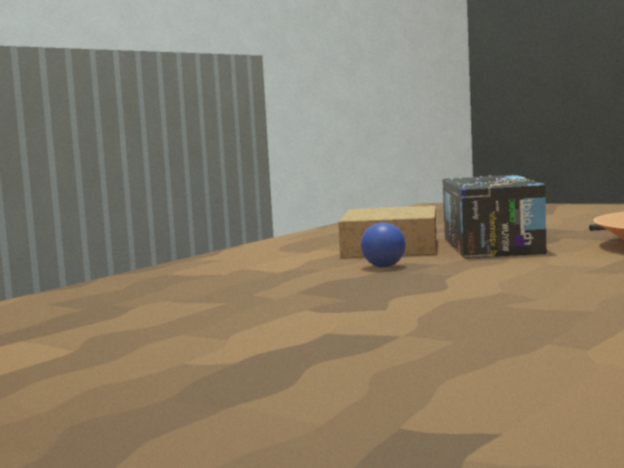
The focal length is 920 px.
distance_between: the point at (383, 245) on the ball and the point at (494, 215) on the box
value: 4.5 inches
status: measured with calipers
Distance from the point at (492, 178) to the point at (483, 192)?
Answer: 3.9 inches.
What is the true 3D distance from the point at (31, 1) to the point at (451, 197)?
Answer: 101.9 inches.
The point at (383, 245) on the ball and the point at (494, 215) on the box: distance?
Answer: 4.5 inches.
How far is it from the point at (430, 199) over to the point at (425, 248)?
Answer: 128.7 inches.
